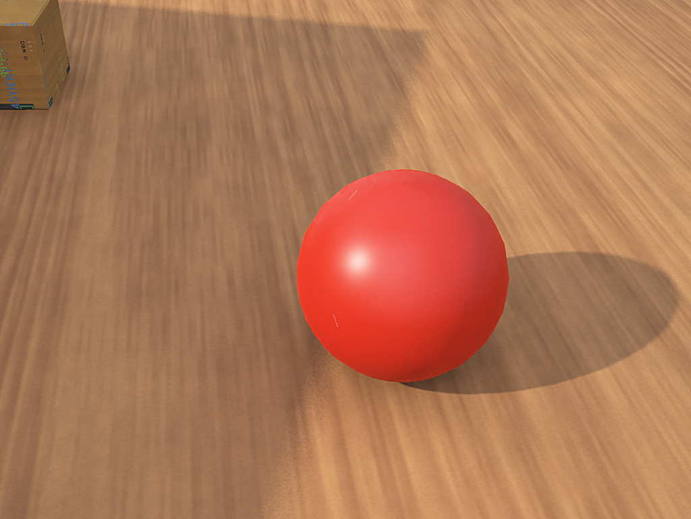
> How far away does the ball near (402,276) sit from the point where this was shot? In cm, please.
20.6 cm
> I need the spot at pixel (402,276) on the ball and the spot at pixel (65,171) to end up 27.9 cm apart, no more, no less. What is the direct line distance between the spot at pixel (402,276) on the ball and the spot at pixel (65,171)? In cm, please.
18 cm
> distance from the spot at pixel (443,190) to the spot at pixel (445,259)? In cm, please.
2 cm
